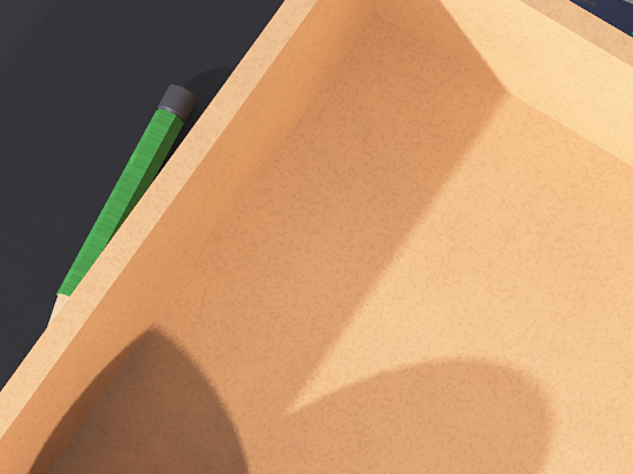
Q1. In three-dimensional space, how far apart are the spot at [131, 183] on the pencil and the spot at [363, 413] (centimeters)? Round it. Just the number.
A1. 11

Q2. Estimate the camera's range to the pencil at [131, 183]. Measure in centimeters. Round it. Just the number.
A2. 86

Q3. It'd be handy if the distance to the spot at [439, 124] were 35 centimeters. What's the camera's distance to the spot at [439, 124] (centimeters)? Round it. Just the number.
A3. 87

